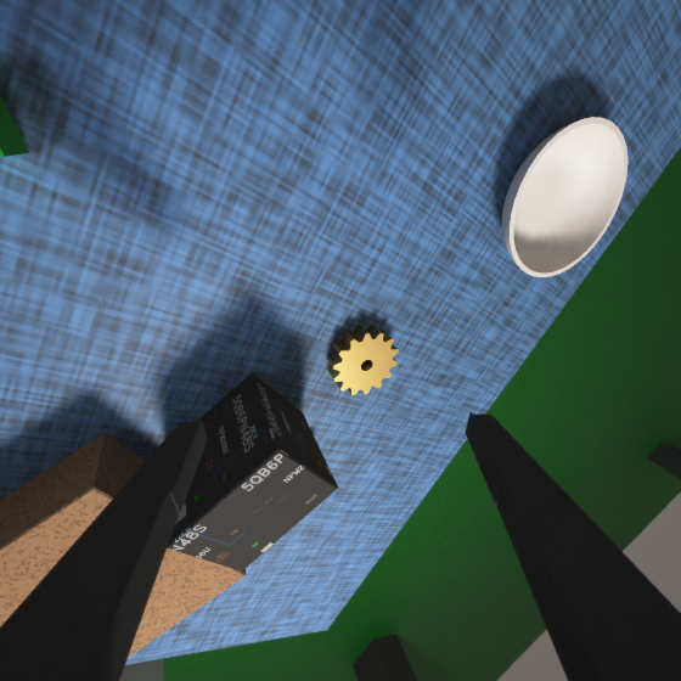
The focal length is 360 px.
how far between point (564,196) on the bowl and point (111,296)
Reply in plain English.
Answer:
It's about 27.7 centimeters.
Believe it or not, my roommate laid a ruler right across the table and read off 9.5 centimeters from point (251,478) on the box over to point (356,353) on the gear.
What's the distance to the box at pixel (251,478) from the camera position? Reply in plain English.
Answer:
Depth: 16.5 centimeters.
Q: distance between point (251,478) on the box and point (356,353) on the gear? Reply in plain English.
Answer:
It's 9.5 centimeters.
